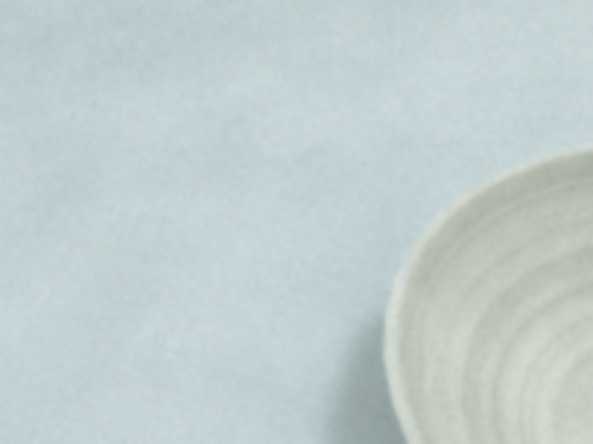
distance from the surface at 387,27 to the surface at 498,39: 51 millimeters
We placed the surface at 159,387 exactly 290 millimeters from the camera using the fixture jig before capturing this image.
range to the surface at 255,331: 303 millimeters
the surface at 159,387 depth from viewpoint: 290 millimeters
